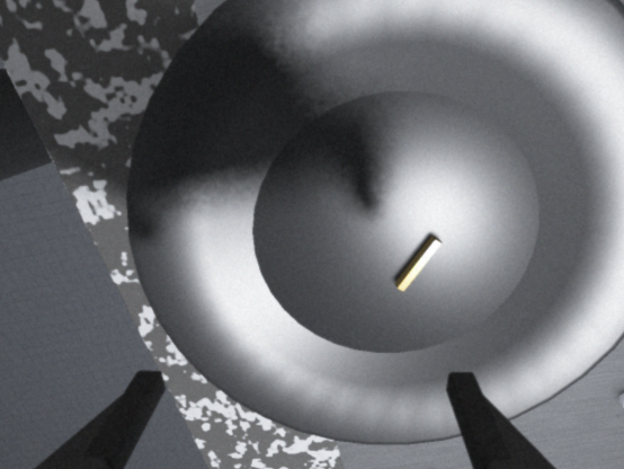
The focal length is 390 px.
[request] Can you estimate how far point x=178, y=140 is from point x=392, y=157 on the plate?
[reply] Somewhere around 9.8 cm.
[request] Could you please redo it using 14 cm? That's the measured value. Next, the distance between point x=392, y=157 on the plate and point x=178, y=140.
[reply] 14 cm, as you mentioned.
